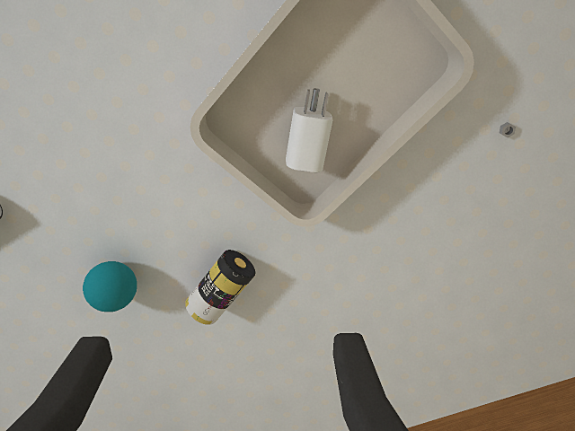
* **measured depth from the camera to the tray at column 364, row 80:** 31.2 centimetres
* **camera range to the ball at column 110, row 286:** 34.5 centimetres
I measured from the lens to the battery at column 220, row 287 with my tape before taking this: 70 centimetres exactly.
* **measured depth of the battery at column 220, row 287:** 70 centimetres
